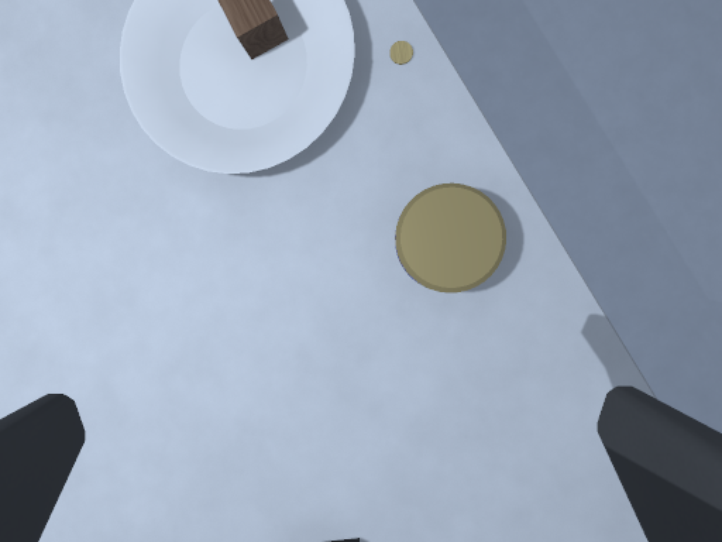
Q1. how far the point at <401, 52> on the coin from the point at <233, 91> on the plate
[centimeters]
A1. About 14.8 cm.

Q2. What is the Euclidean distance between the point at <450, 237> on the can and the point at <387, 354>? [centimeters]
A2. About 11.4 cm.

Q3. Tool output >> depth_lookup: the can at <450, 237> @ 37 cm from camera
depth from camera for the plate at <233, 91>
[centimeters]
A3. About 42 cm.

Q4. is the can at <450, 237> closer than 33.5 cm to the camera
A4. No.

